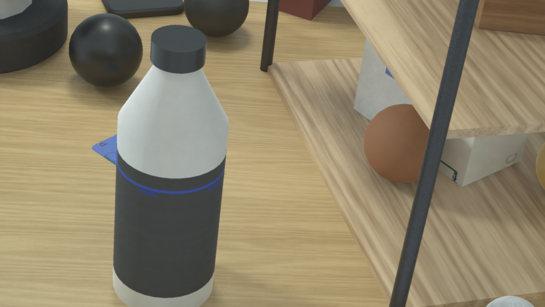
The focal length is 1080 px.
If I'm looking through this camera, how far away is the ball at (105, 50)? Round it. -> 32 in.
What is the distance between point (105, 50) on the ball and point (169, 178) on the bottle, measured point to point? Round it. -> 10 in.
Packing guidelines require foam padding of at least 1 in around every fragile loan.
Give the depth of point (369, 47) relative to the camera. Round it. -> 32 in.
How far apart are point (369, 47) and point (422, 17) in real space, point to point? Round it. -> 5 in.
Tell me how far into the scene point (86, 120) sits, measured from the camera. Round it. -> 32 in.
